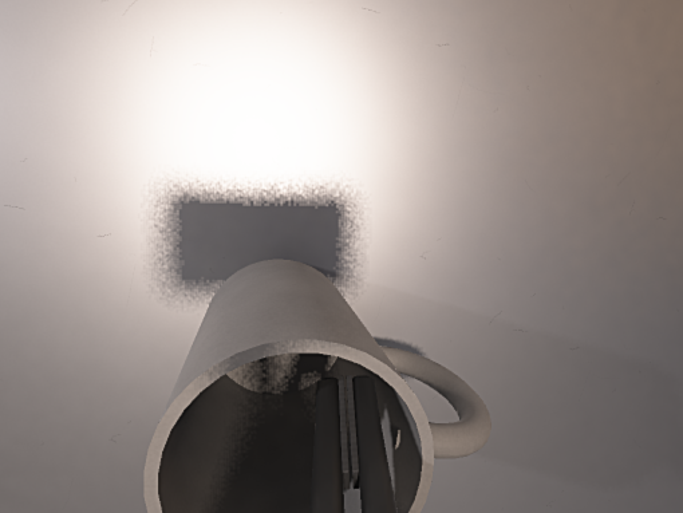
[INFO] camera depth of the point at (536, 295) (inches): 9.1
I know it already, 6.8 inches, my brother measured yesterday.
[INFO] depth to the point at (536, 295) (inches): 6.8
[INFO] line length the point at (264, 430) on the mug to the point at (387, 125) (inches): 4.1
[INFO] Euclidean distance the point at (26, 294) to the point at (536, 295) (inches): 7
